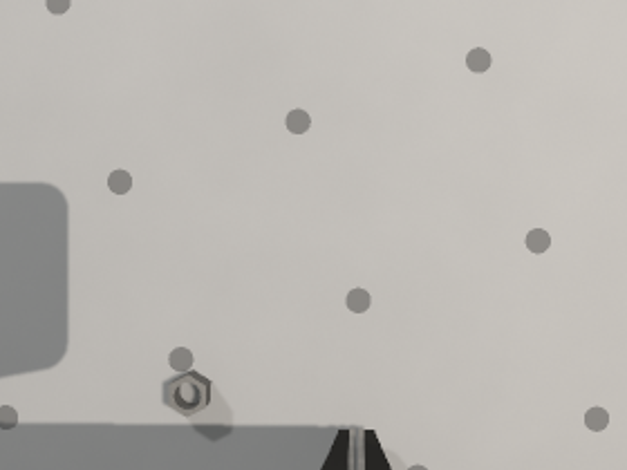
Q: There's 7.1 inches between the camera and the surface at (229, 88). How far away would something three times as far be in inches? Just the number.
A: 21.3
